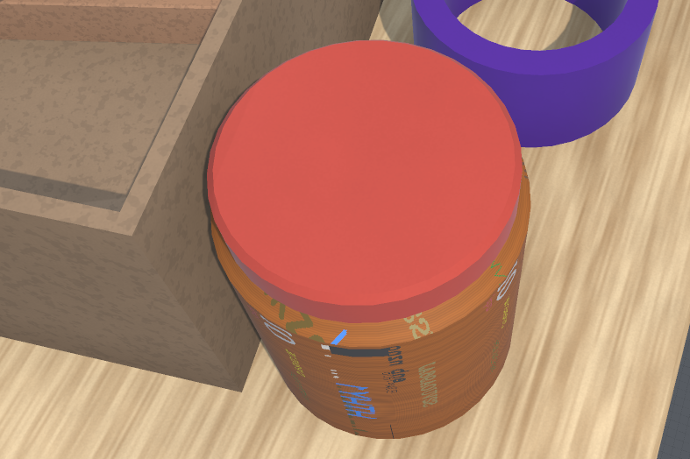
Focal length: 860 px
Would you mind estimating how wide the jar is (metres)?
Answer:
0.083 metres.
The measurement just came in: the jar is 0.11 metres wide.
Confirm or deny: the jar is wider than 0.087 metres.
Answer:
Yes.
